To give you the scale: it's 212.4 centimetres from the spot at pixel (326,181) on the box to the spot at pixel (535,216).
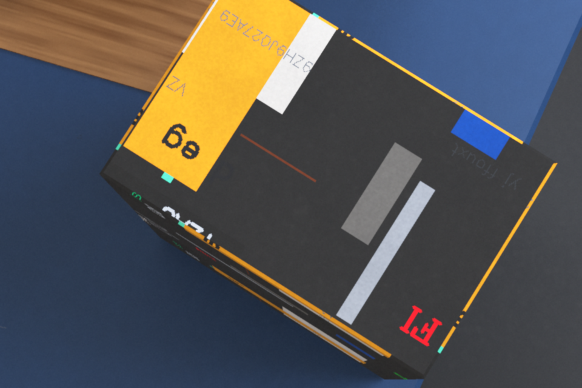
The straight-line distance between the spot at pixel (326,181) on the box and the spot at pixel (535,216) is 212.4 centimetres.
